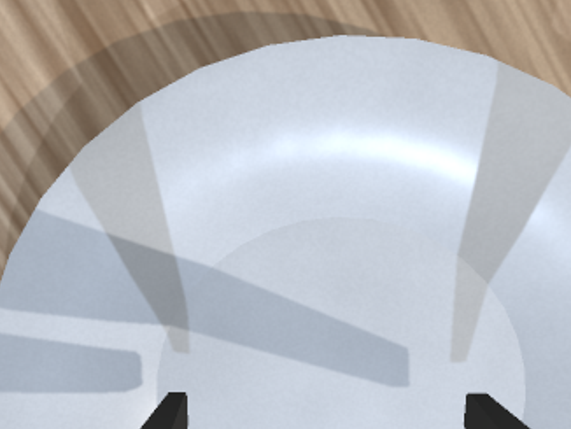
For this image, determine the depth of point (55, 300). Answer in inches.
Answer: 4.2
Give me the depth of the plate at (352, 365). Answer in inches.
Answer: 4.7
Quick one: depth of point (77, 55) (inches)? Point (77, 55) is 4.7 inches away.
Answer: 4.7
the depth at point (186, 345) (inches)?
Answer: 4.7
